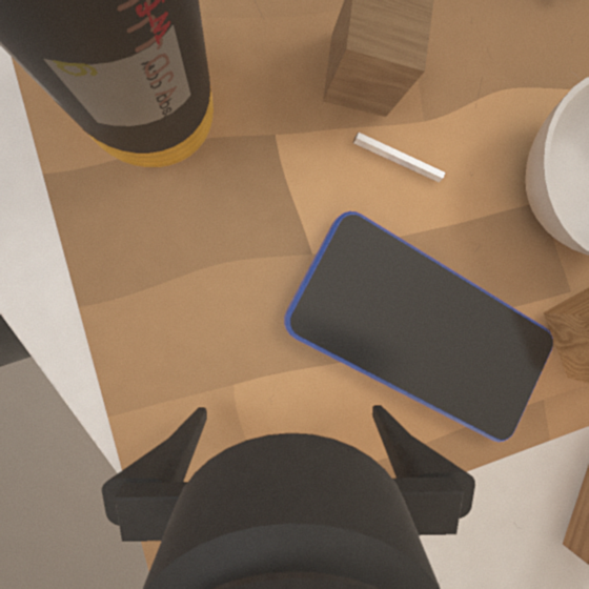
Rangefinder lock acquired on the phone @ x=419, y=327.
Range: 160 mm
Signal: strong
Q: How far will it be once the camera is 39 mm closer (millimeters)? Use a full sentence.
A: That would be 121 mm.
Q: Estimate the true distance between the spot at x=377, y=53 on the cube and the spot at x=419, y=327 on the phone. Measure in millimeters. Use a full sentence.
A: Between the spot at x=377, y=53 on the cube and the spot at x=419, y=327 on the phone, the distance is 125 mm.
